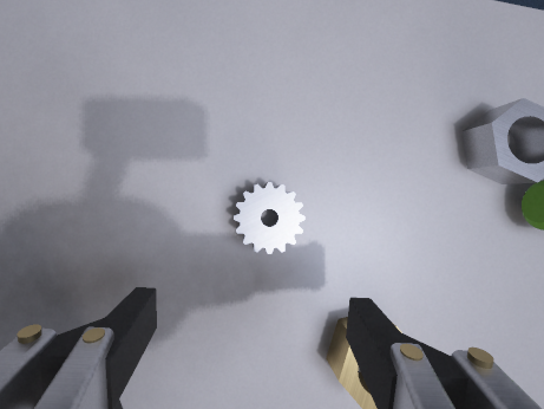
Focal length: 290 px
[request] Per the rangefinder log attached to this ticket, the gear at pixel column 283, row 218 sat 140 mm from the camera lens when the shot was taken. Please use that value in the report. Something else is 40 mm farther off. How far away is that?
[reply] 180 mm
